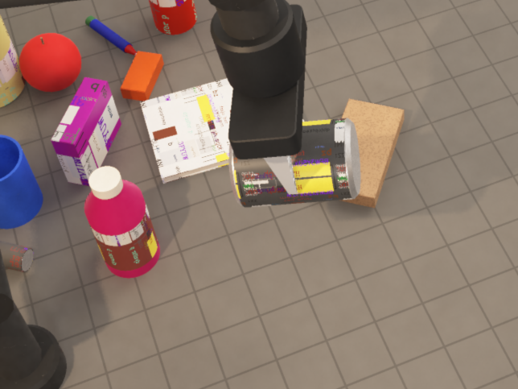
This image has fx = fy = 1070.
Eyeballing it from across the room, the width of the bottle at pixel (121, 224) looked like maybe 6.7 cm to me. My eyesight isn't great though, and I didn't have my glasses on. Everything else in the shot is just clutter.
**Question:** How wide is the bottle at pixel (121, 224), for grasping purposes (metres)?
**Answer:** Approx. 0.056 m

